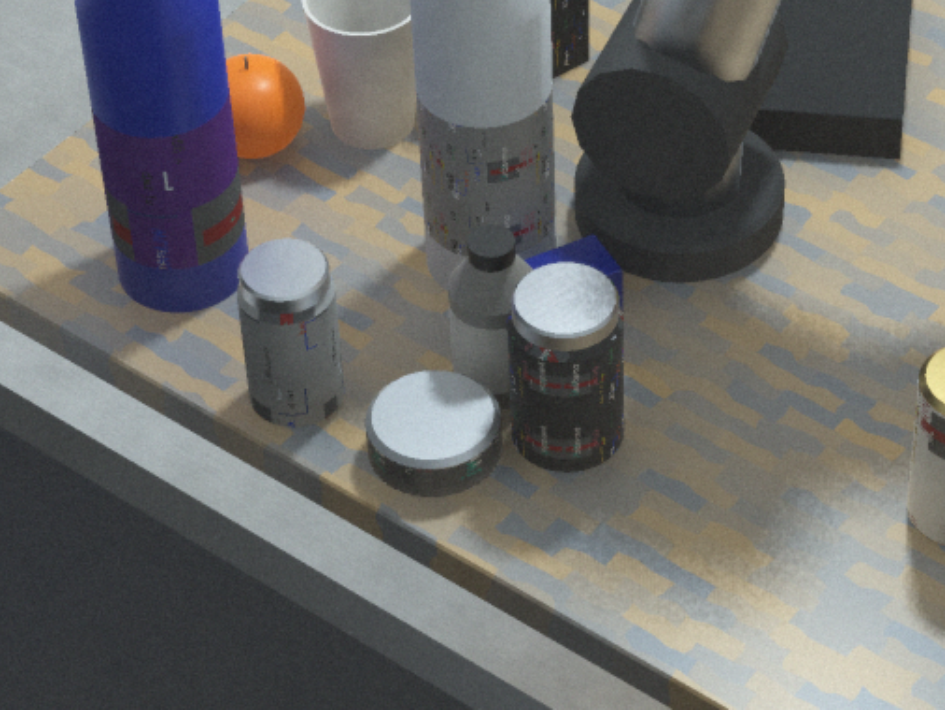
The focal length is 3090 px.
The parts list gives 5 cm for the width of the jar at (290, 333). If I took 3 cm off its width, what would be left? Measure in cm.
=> 2 cm
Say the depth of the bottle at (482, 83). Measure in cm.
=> 164 cm
